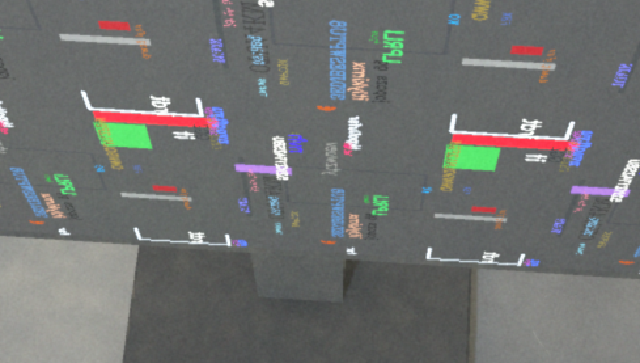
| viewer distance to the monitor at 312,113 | 56.9 centimetres |
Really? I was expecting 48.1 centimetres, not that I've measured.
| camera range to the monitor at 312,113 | 56.9 centimetres |
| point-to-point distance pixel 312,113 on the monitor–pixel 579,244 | 19.4 centimetres |
